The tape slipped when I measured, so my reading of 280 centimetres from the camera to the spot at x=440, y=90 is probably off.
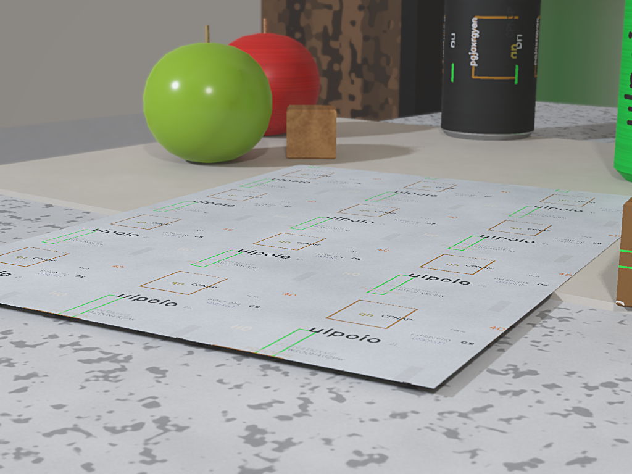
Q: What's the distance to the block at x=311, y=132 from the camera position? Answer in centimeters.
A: 64.3
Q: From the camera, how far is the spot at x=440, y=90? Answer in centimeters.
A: 214.4
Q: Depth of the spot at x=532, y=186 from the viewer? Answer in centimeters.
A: 56.1
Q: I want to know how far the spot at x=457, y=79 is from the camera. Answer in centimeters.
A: 73.2
